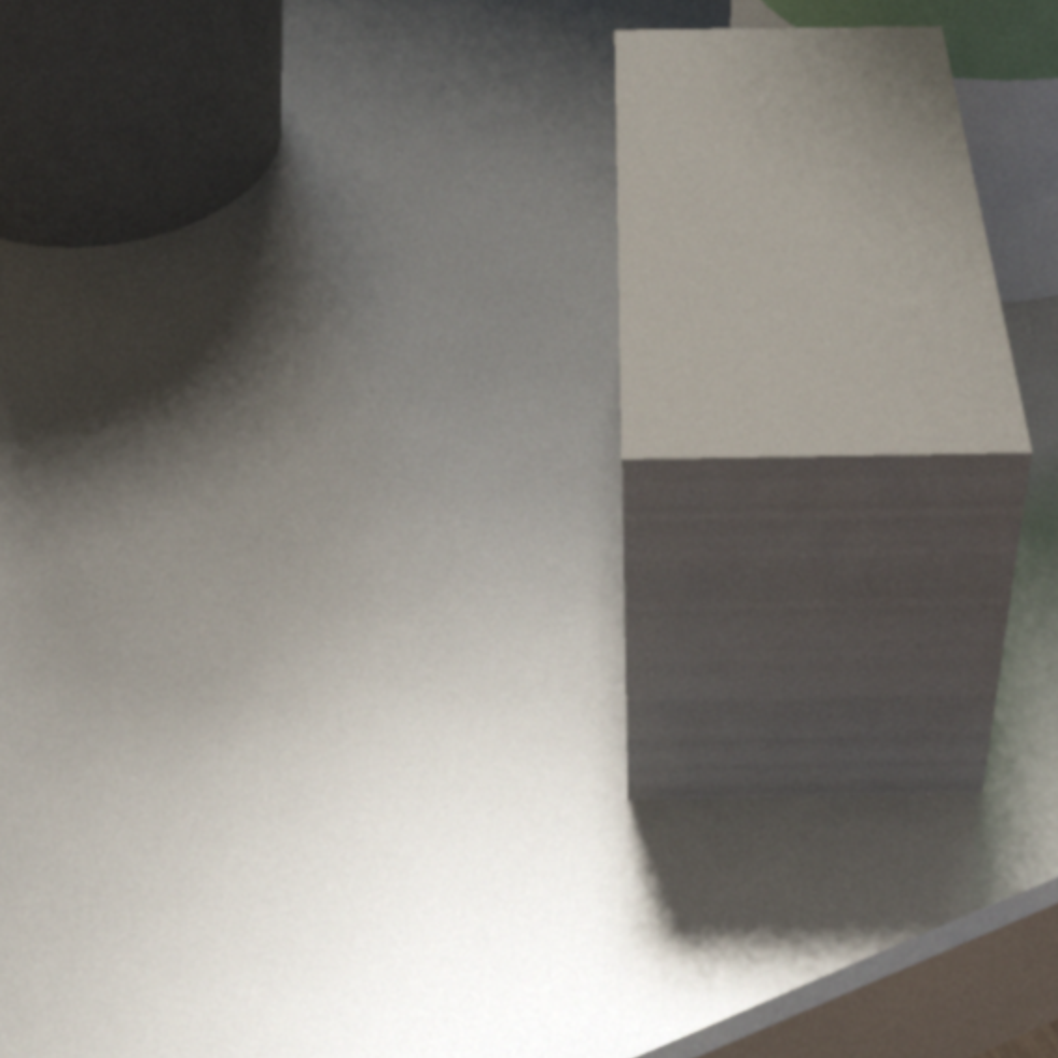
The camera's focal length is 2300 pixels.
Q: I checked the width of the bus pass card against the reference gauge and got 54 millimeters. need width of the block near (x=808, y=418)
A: 43 millimeters
